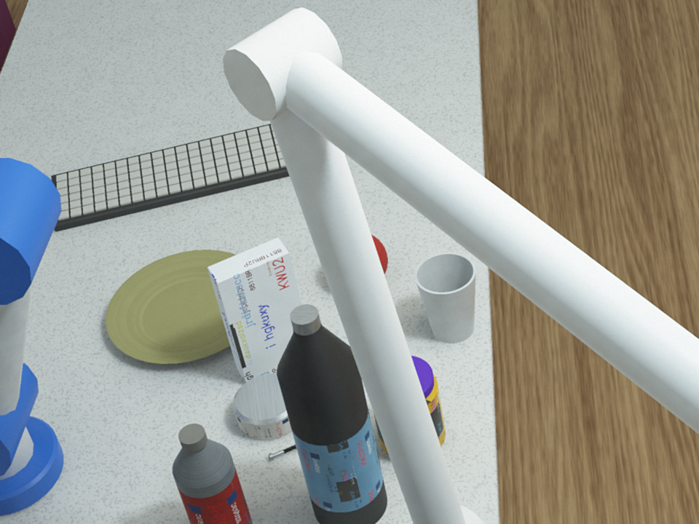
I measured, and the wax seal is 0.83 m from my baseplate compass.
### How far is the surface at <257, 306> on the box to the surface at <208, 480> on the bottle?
0.28 m

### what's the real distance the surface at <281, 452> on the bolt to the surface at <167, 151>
0.67 m

